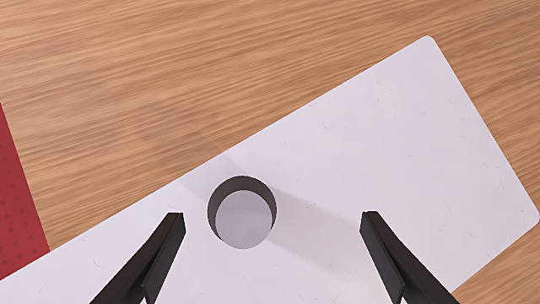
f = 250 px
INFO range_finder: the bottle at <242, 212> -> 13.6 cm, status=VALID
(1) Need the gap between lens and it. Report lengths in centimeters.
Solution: 13.6 cm
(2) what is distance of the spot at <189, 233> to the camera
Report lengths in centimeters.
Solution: ~24.4 cm
